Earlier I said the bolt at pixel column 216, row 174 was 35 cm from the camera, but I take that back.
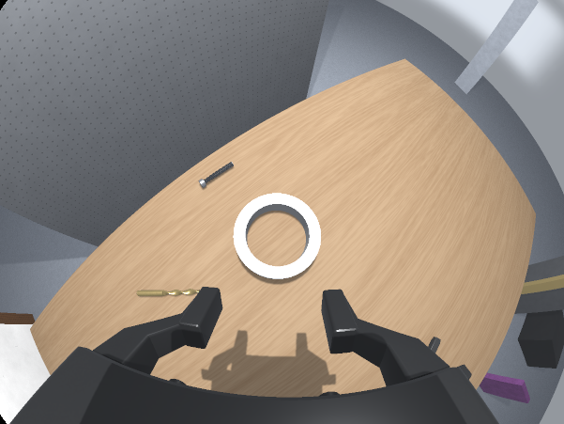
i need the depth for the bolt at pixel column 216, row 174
The bolt at pixel column 216, row 174 sits about 29.3 cm away.

